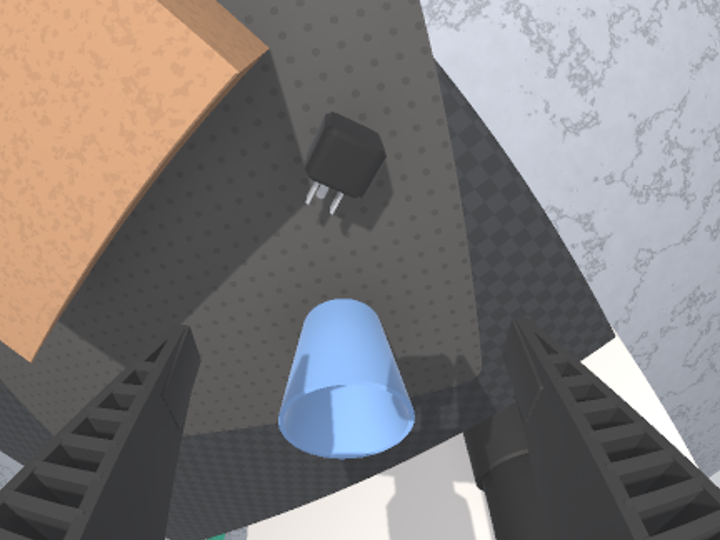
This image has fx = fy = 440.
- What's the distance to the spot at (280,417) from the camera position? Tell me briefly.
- Depth: 21.8cm.
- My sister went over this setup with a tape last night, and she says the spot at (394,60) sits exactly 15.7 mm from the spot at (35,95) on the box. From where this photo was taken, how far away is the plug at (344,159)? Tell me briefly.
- The plug at (344,159) sits about 18.5cm away.
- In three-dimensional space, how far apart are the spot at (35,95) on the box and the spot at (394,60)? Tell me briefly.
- About 15.7cm, going by the photo. Is 15.7 mm a typo?
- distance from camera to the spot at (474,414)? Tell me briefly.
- The camera is 35.4cm from the spot at (474,414).
